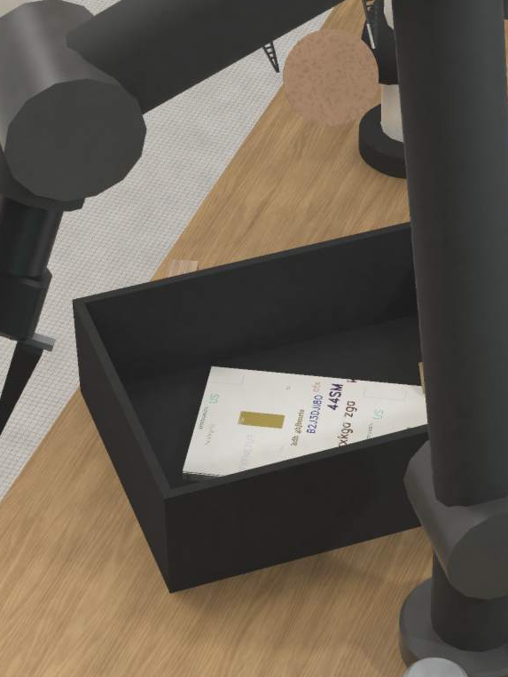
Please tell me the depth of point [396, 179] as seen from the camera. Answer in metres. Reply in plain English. Point [396, 179] sits about 2.52 meters away.
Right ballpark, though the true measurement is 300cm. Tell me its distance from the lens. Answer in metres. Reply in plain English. It's 3 meters.
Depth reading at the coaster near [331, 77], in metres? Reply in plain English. 2.56 meters.
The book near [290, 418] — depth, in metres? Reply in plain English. 2.61 meters from the camera.
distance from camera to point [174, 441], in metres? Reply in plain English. 2.6 meters.
